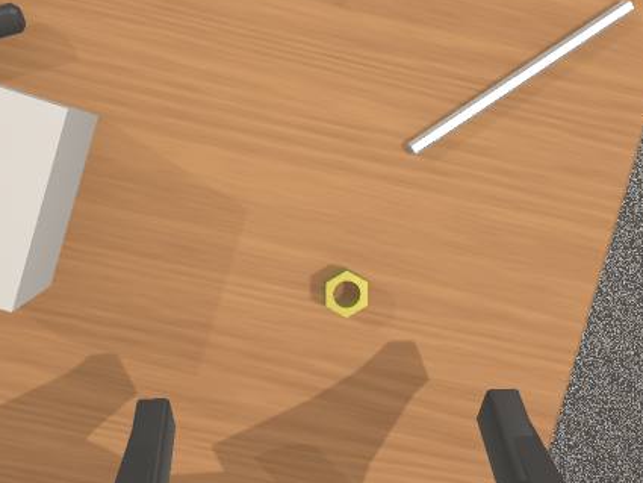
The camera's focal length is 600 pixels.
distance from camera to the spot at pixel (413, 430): 15.2 centimetres
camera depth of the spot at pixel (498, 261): 14.8 centimetres
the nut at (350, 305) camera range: 14.1 centimetres
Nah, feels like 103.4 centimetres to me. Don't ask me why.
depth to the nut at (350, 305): 14.1 centimetres
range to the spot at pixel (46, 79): 12.8 centimetres
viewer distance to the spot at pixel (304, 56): 13.5 centimetres
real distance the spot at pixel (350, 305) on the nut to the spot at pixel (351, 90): 5 centimetres
